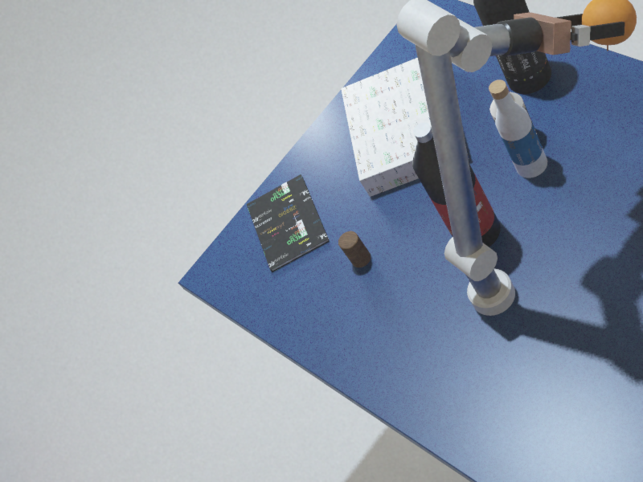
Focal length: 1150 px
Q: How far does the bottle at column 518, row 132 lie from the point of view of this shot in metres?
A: 2.03 m
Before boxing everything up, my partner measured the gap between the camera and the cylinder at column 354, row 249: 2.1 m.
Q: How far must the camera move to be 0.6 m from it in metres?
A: 1.5 m
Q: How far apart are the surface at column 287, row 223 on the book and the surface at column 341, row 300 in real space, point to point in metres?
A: 0.23 m
